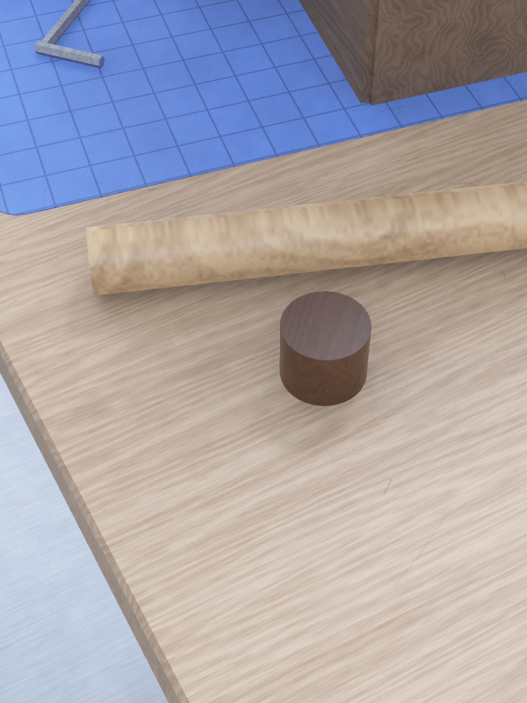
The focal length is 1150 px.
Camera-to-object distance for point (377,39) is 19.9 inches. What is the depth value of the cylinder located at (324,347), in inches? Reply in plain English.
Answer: 16 inches.
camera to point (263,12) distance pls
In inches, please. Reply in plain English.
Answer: 22.9 inches.
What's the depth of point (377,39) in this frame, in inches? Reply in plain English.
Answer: Depth: 19.9 inches.
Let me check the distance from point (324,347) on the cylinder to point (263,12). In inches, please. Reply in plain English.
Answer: 9.7 inches
